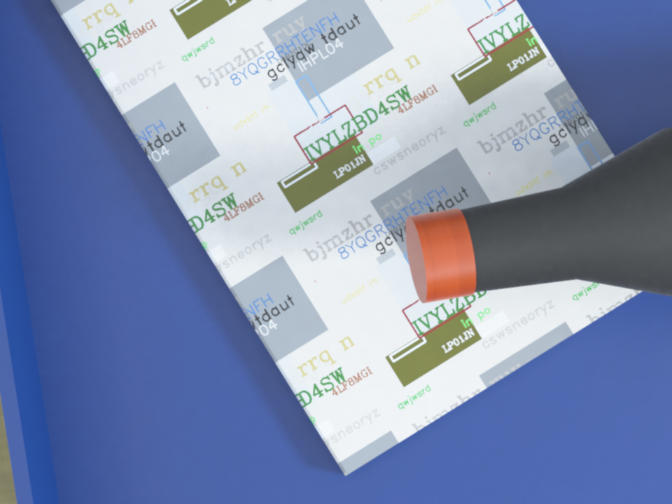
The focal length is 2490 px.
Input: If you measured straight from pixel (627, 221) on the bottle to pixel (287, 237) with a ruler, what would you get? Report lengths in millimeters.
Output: 130 mm.
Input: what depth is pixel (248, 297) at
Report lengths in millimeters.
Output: 891 mm.
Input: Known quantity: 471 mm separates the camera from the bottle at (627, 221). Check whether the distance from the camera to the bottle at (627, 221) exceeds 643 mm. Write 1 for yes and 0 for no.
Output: 0
